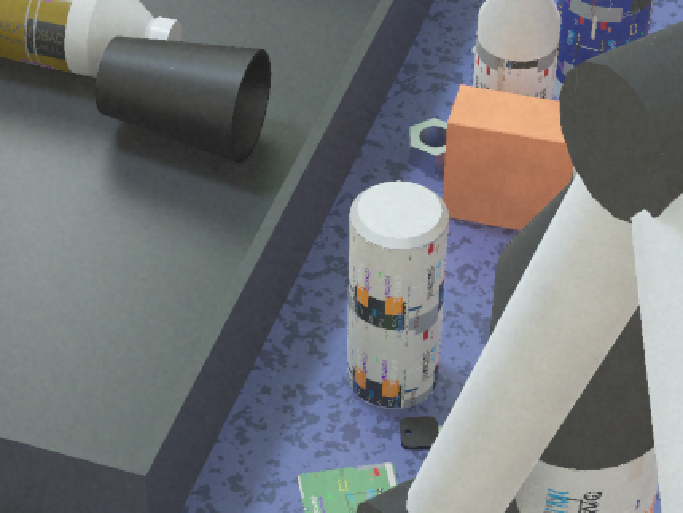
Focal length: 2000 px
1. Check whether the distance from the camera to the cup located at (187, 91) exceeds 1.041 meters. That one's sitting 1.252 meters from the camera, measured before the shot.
yes
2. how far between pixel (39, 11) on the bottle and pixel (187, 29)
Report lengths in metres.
~0.122 meters
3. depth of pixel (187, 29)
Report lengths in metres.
~1.394 meters
